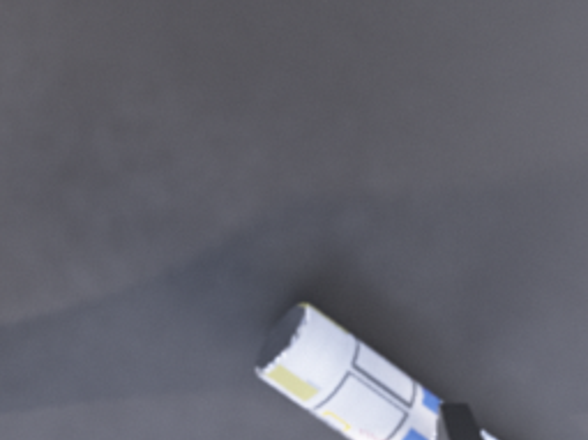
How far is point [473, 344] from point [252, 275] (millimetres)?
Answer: I get 30 millimetres.
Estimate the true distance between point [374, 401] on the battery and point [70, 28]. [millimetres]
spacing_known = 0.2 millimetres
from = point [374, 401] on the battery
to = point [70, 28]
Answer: It looks closer to 56 millimetres, so I'd double-check that 0.2 millimetres.
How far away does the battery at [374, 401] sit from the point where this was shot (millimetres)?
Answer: The depth is 113 millimetres.
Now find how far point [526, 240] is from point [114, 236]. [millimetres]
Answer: I get 50 millimetres.
